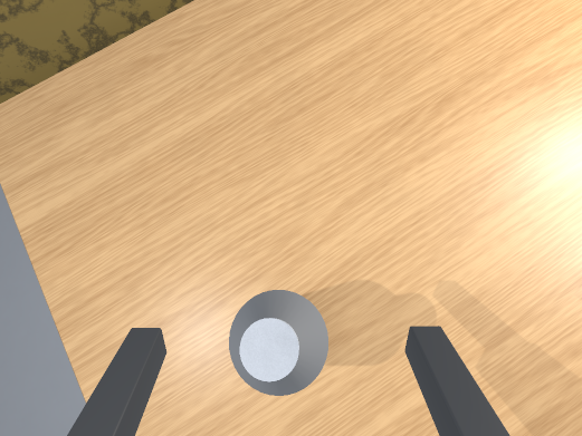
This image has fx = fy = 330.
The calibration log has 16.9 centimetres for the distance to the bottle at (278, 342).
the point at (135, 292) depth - 38.9 centimetres.
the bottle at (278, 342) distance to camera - 16.9 centimetres.
